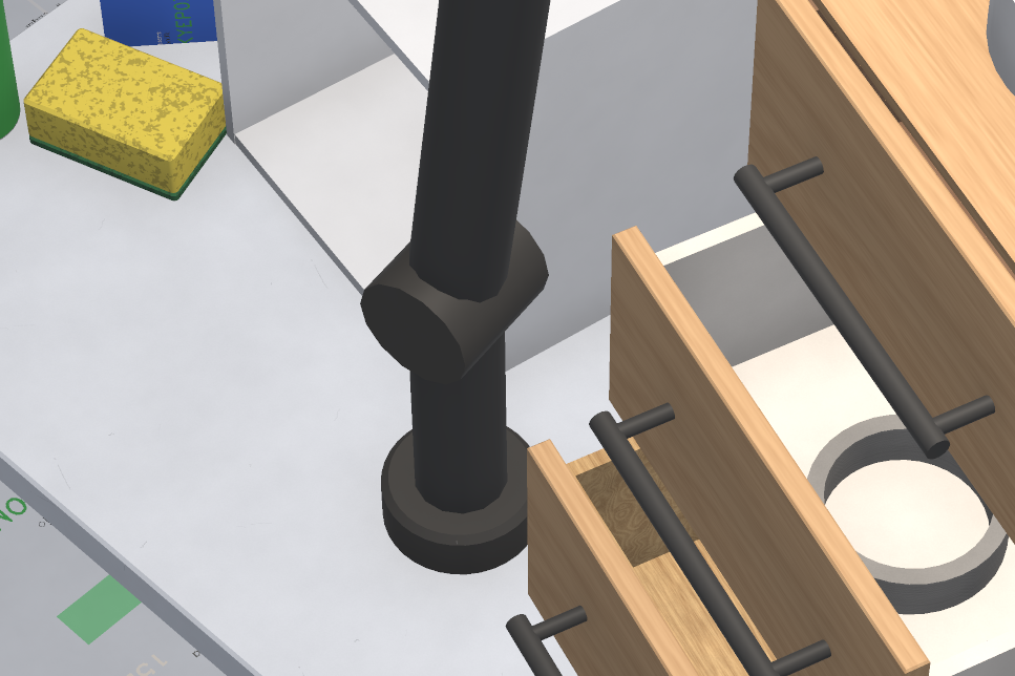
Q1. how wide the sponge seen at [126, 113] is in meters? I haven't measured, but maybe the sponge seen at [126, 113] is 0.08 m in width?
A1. 0.07 m

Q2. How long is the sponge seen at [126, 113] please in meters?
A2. 0.11 m

